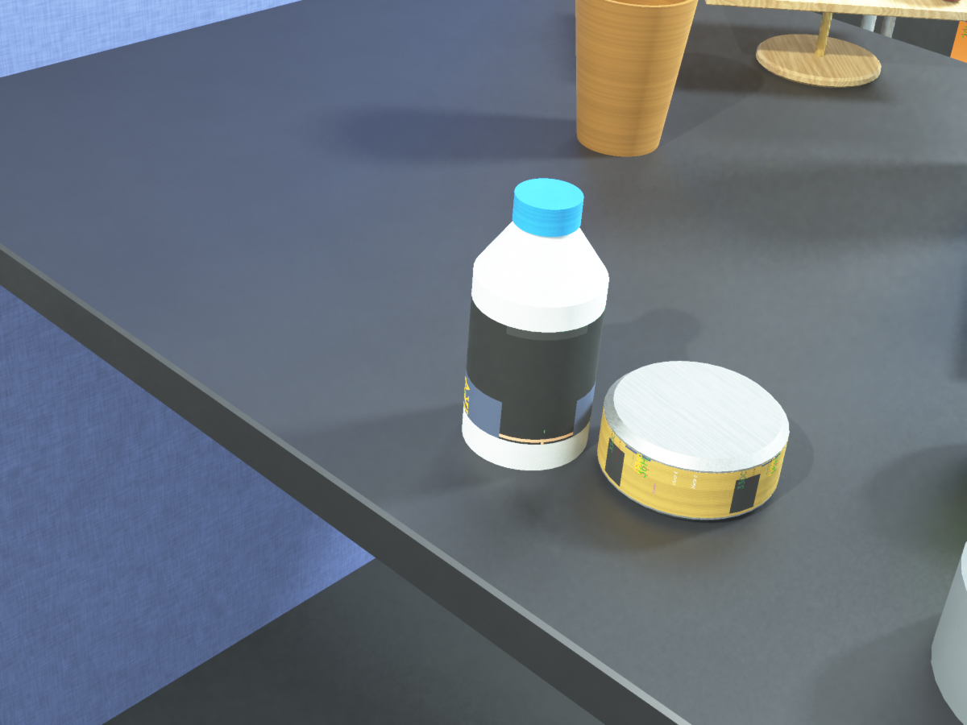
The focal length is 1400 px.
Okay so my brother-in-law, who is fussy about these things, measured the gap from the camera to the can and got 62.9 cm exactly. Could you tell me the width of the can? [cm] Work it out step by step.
Depth = 62.9 cm, as given
Edge pixels: (601, 425), (783, 456)
Span in the image = sqrt((783 - 601)^2 + (456 - 425)^2) = 185 px
Real span = depth * span in the image / focal length = 62.9 * 185 / 1400 = 8.3 cm
